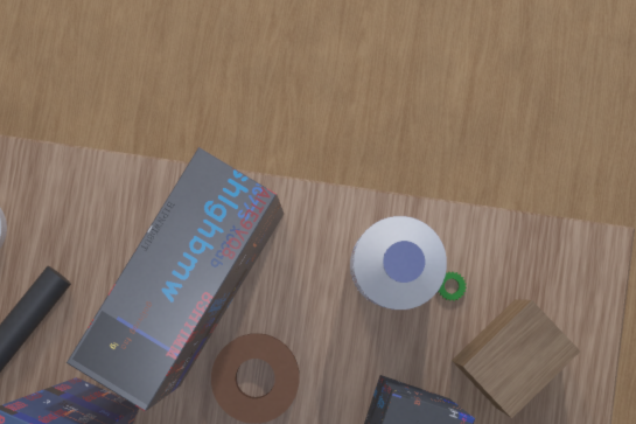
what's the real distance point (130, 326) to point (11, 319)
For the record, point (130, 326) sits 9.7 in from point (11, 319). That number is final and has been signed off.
9.7 in.
